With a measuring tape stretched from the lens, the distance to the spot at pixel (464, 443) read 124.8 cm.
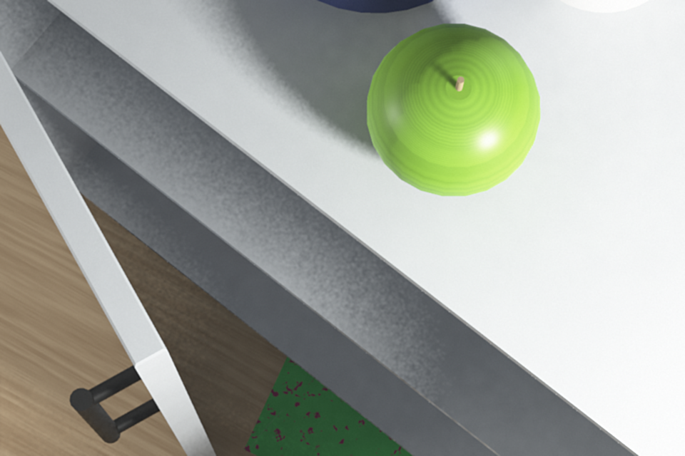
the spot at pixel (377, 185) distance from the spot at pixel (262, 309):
48.1 cm
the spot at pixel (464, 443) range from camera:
124.8 cm
